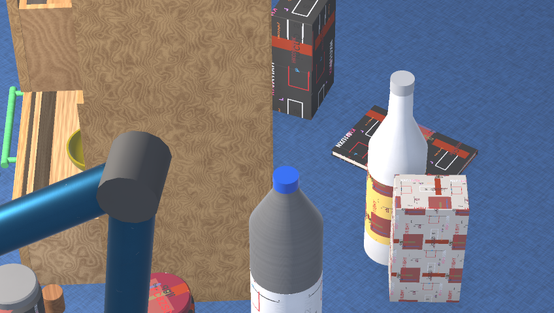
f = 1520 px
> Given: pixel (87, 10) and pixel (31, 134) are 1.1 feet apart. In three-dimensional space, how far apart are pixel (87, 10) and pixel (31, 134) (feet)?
1.1 feet
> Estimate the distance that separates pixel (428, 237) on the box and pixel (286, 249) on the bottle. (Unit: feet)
0.6 feet
